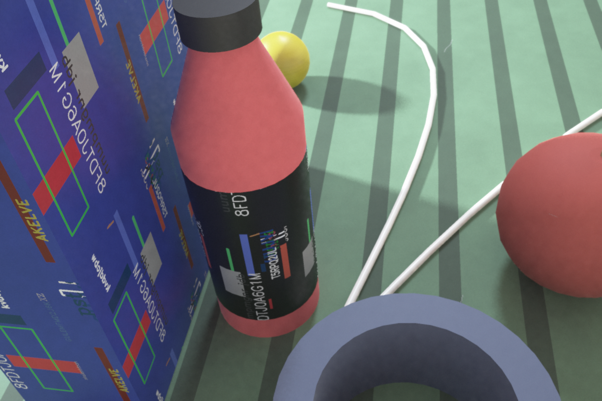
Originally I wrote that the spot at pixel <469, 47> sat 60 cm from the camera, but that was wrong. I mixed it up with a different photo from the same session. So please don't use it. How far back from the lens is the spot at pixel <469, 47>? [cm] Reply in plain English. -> The depth of the spot at pixel <469, 47> is 49.5 cm.
